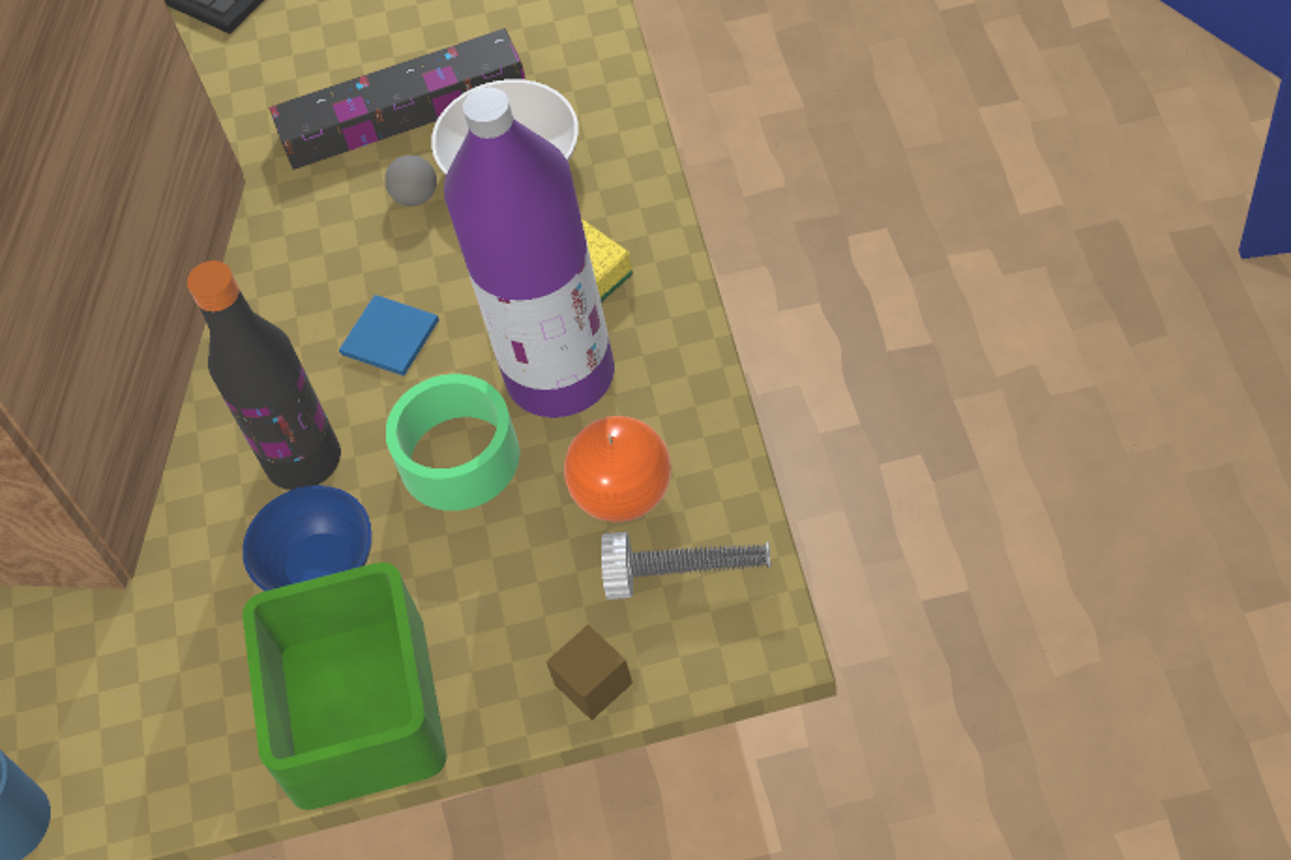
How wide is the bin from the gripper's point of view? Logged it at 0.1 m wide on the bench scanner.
0.1 m
